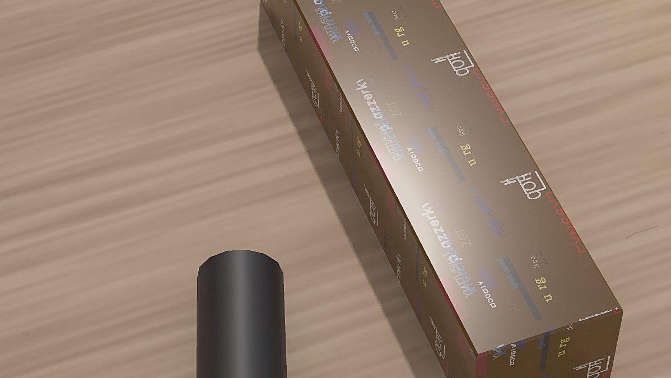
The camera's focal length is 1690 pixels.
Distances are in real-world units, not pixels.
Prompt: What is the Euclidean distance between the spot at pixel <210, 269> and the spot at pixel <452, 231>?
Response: 0.075 meters

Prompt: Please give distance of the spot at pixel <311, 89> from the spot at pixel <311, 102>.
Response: 0.006 meters

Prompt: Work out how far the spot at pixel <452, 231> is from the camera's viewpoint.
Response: 0.506 meters

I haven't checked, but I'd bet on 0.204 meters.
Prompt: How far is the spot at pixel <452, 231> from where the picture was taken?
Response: 0.506 meters

